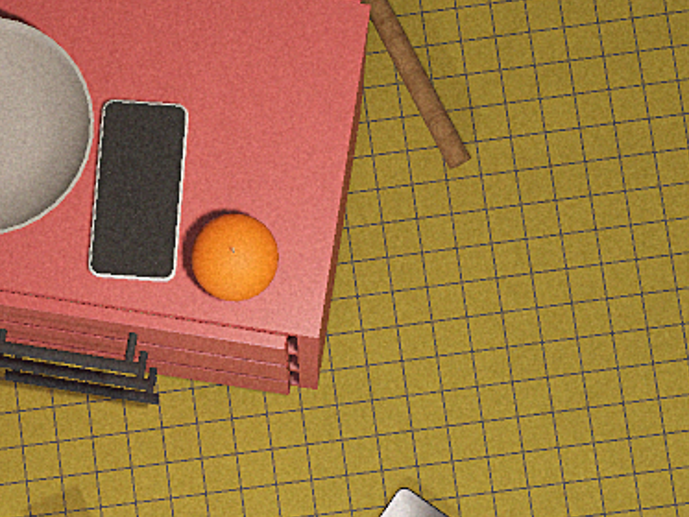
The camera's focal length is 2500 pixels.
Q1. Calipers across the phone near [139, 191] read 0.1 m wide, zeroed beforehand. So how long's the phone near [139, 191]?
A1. The longest visible dimension of the phone near [139, 191] is 0.21 m.

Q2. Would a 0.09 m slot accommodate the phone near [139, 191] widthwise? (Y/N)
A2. N

